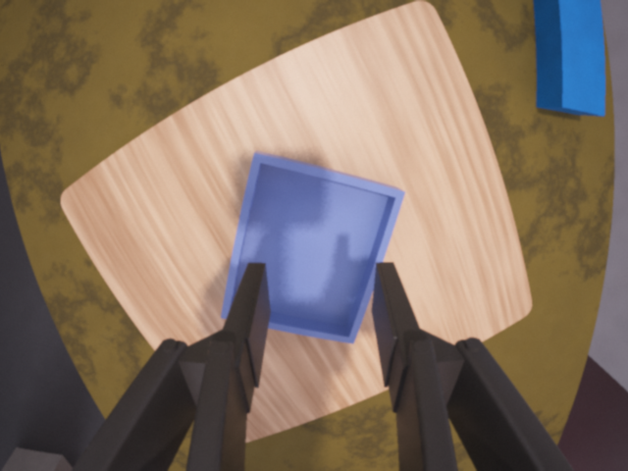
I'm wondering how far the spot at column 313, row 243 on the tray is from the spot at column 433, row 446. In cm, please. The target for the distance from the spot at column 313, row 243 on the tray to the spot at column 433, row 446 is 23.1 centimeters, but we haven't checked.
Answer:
18.3
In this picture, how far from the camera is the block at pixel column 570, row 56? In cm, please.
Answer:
18.4
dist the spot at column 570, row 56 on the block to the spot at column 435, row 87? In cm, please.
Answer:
10.5
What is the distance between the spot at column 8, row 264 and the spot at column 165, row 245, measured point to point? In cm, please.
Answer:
132.9
